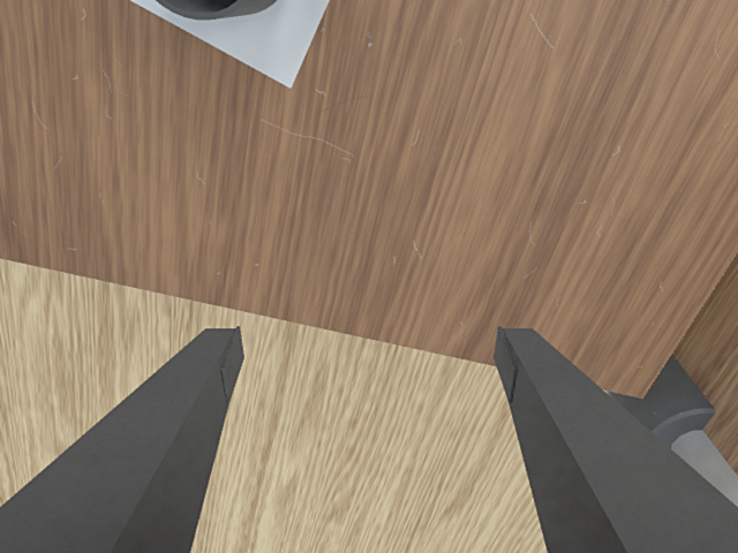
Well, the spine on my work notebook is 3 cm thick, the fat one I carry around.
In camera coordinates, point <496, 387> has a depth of 129.4 cm.
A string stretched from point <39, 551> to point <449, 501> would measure 159.6 cm.
